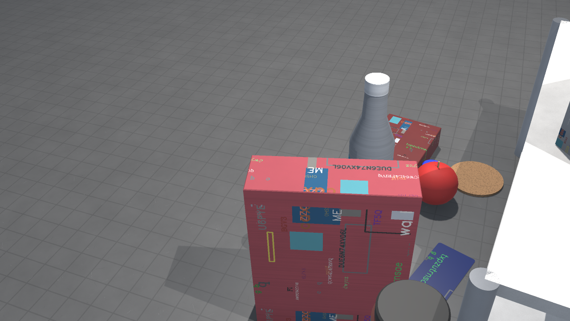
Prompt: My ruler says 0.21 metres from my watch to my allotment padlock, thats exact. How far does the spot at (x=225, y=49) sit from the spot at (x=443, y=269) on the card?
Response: The Euclidean distance from the spot at (x=443, y=269) on the card to the spot at (x=225, y=49) measures 0.77 metres.

